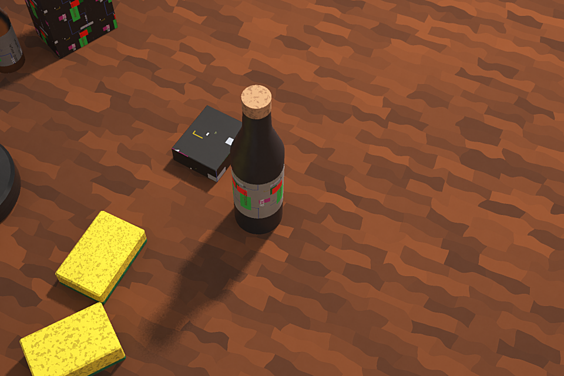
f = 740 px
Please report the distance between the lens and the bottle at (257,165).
I'd say 0.793 meters.

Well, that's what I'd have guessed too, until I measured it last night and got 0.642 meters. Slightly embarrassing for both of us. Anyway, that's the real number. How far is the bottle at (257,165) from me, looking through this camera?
The camera is 0.642 meters from the bottle at (257,165).

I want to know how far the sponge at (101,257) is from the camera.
0.701 meters from the camera.

